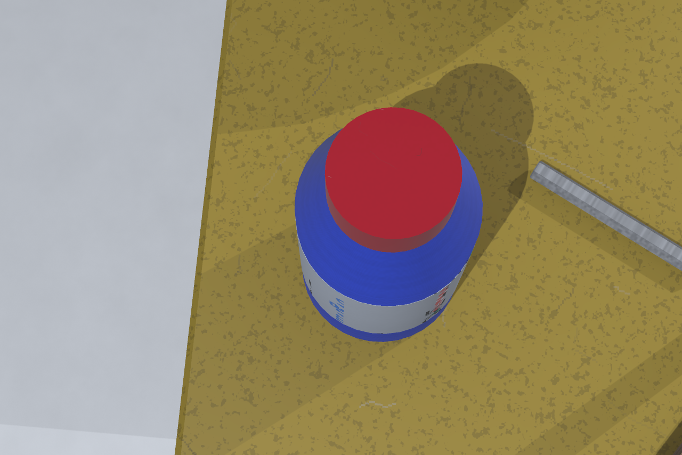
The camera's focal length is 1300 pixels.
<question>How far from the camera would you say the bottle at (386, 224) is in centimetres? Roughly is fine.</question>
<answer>28 cm</answer>
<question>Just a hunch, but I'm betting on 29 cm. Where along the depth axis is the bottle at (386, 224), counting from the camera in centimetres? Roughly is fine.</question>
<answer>28 cm</answer>
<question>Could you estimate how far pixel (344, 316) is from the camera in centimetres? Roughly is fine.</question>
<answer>34 cm</answer>
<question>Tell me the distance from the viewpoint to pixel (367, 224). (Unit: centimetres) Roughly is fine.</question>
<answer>28 cm</answer>
